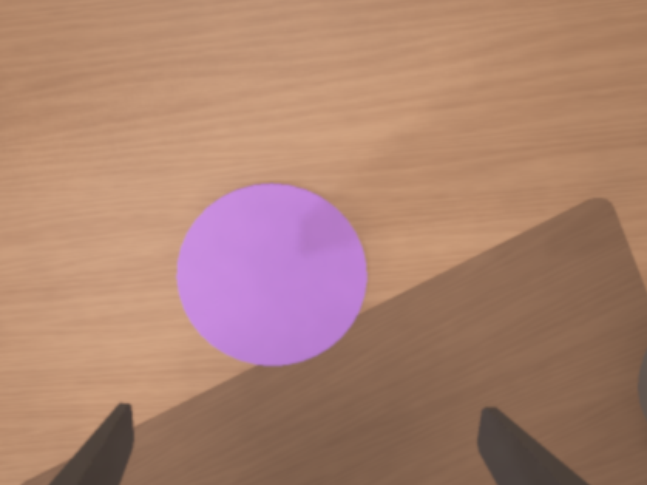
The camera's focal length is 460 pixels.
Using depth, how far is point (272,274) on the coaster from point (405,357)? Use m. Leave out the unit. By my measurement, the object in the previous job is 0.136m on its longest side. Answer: 0.09
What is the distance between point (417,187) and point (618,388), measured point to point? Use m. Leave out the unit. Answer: 0.165
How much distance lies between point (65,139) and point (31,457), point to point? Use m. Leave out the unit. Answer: 0.196
